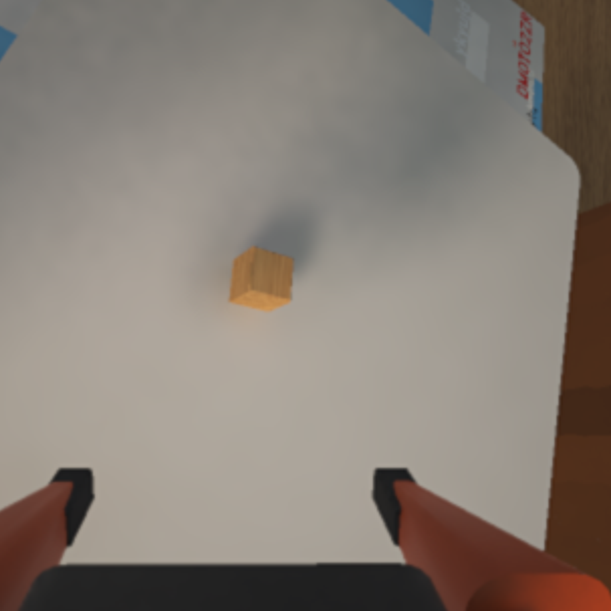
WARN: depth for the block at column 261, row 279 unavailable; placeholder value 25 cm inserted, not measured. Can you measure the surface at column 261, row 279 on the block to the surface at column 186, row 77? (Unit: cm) around 12 cm
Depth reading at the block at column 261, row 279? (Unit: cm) around 25.2 cm
